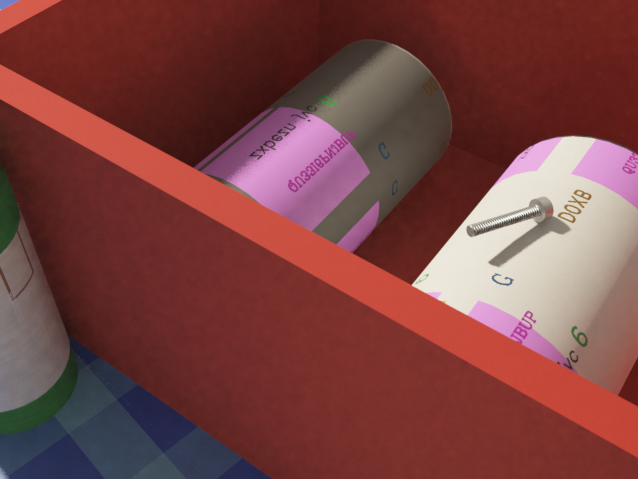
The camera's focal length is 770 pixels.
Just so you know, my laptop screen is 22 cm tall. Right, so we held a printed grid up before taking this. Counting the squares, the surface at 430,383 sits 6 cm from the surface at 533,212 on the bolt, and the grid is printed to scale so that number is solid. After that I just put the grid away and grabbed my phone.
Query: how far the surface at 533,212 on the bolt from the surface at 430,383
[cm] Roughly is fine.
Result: Straight line: 6 cm.
